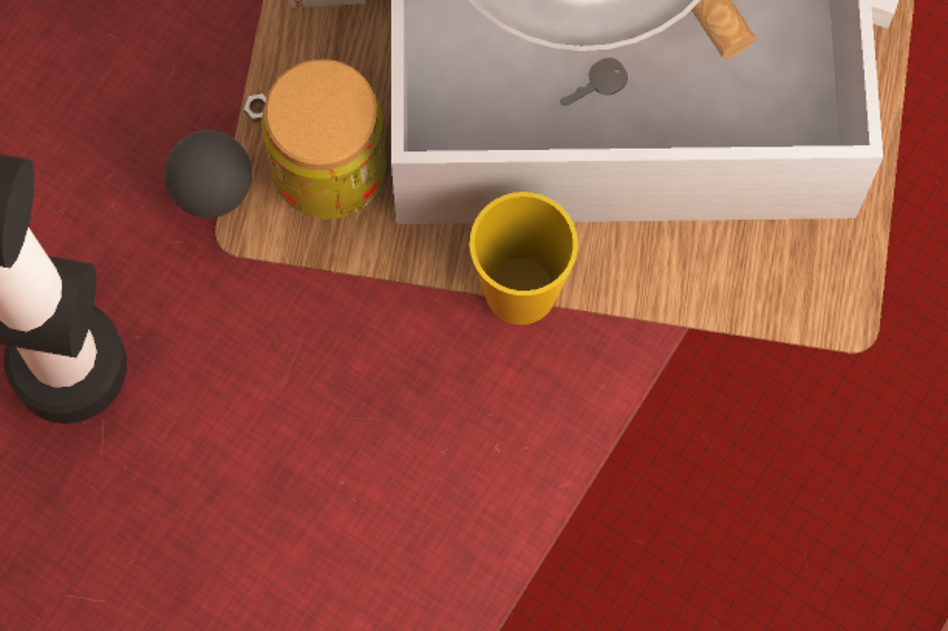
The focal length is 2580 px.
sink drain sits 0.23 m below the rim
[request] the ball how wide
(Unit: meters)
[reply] 0.06 m.
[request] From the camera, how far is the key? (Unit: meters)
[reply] 1.72 m.
